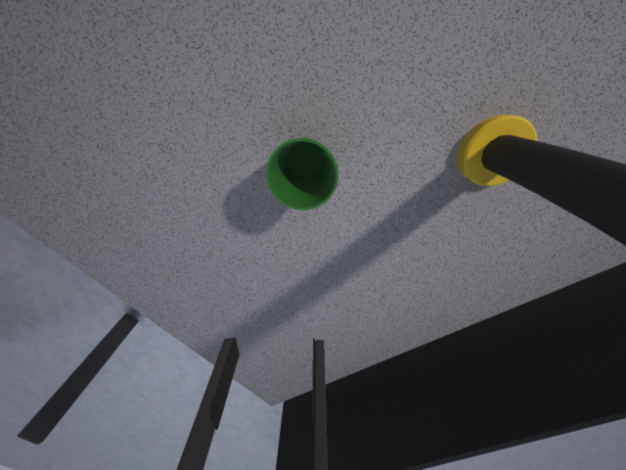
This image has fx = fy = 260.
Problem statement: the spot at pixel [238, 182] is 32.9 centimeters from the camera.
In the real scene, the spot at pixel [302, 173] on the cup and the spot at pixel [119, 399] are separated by 222.6 centimeters, point to point.
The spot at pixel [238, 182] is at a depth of 32.9 centimeters.
